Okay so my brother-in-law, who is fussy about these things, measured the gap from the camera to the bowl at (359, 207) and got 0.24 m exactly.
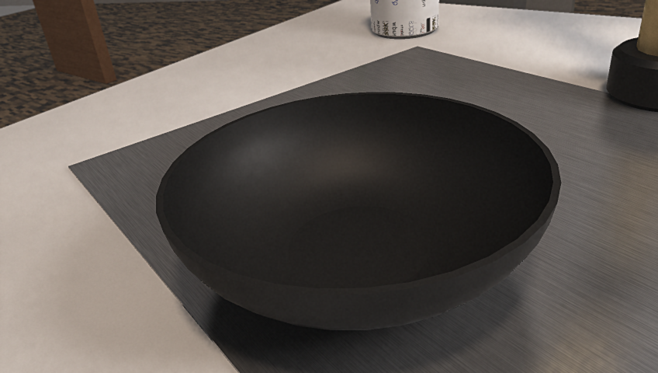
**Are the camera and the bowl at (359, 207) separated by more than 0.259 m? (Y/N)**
N

